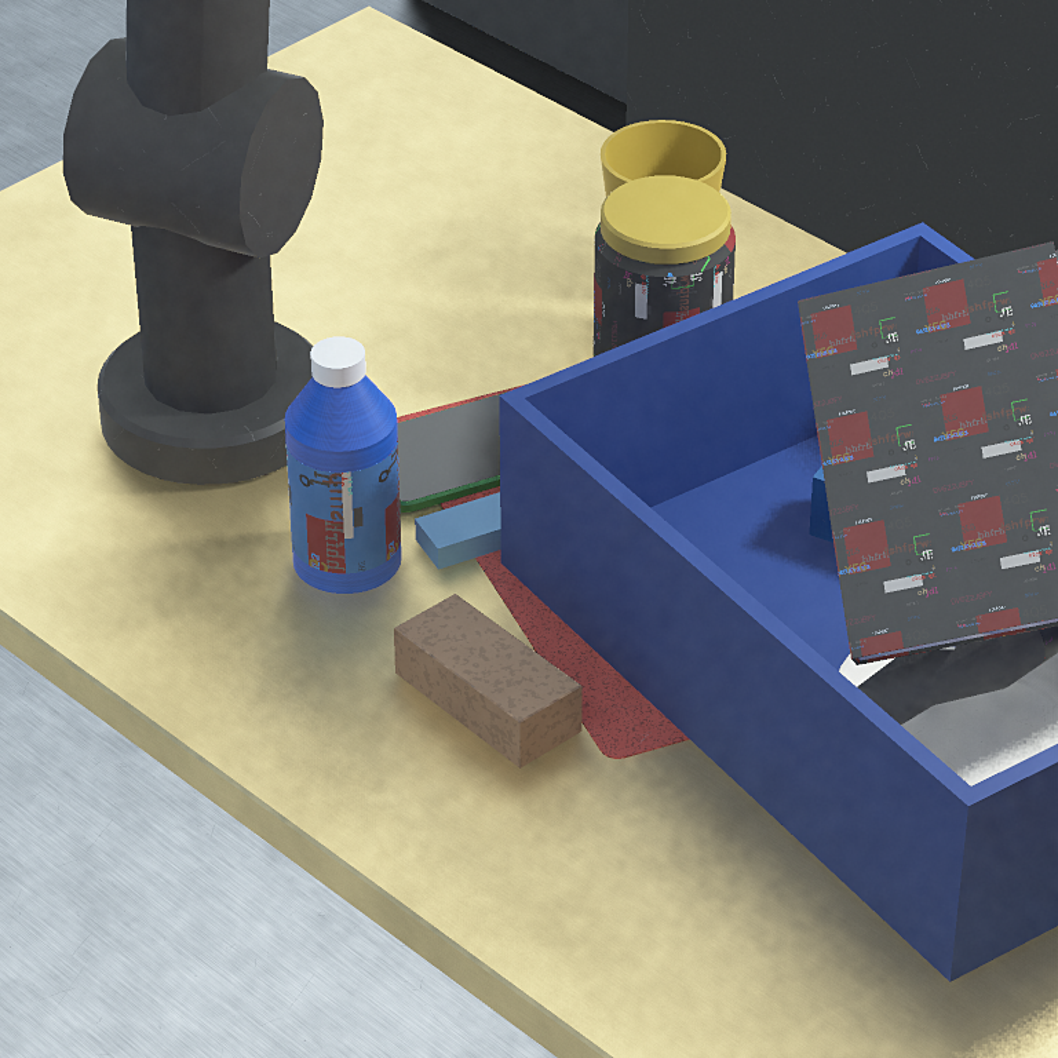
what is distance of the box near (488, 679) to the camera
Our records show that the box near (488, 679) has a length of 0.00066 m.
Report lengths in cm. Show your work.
0.00066 m can't be right, so I'll go by the picture.
Physical span ≈ 11.2 cm
Opposite edges: (408, 619), (566, 738)
Span in the image = √((566 − 408)² + (738 − 619)²) = 198 px
Focal length ≈ 3490 px
Depth = focal length × physical span / span in the image = 3490 × 11.2 / 198 = 197.4 cm
